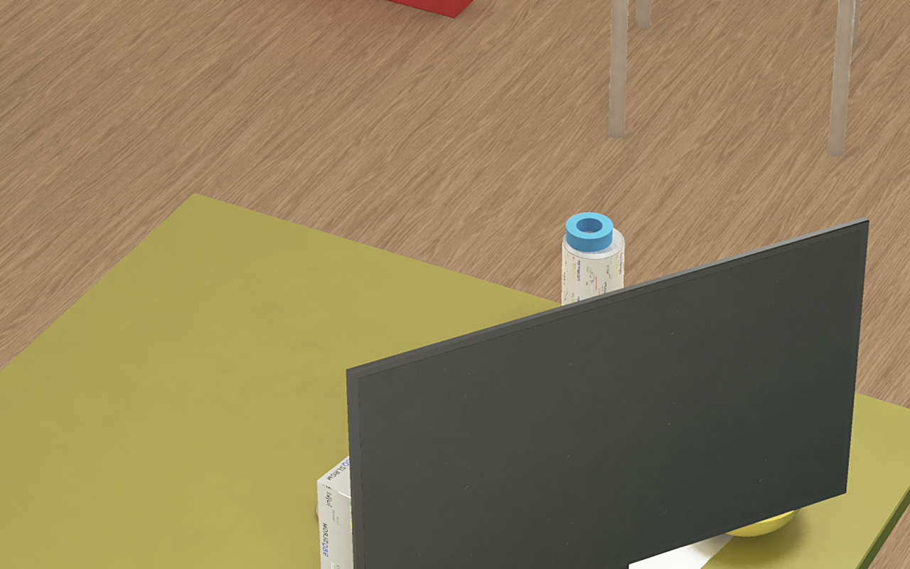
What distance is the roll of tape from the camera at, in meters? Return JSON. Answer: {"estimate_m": 3.56}
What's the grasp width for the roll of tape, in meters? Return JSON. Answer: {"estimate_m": 0.05}
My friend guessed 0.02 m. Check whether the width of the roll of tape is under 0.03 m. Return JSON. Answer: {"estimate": false}
